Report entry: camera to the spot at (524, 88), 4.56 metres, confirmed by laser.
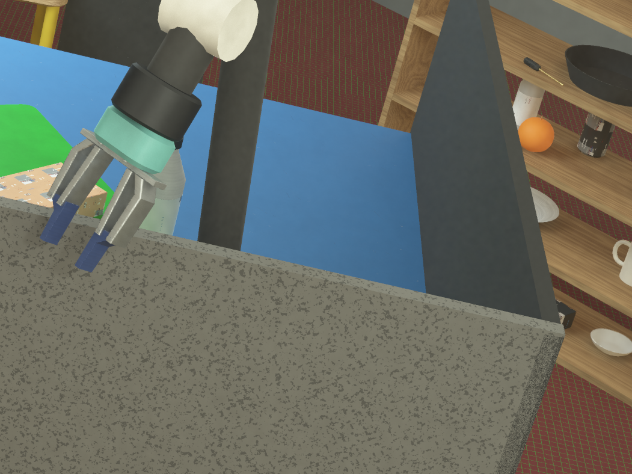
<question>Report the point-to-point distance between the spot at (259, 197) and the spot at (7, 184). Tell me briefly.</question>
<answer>0.45 metres</answer>
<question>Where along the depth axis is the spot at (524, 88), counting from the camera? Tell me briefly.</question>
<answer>No need to estimate: it's 4.56 metres.</answer>
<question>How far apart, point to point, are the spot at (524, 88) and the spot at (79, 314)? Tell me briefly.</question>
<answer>I get 2.7 metres.</answer>
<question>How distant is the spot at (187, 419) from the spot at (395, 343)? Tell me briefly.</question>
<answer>I get 0.25 metres.</answer>
